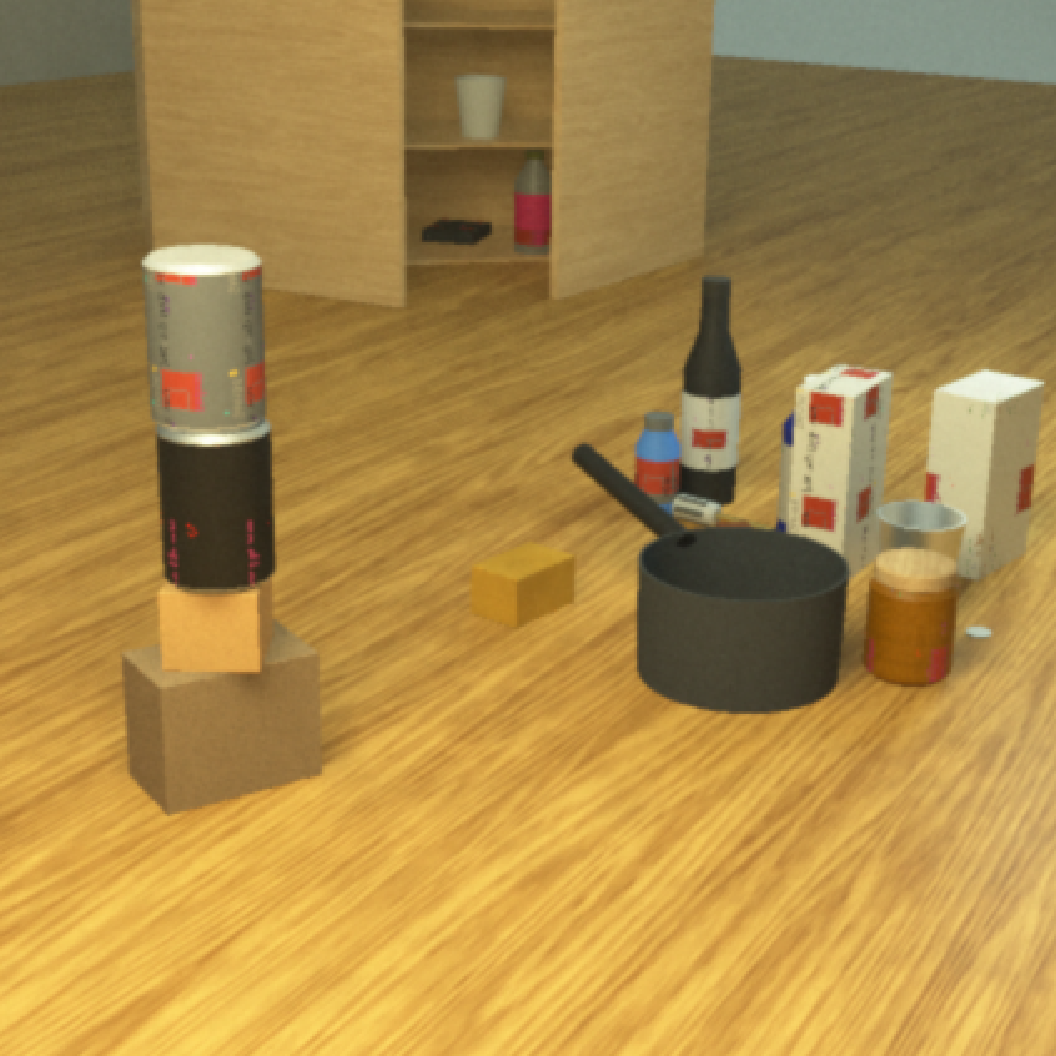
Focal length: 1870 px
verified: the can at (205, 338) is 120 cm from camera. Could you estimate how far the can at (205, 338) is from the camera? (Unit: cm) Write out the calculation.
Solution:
Depth = 120.0 cm (your figure)
There's nothing to calculate: the depth is 120.0 cm.
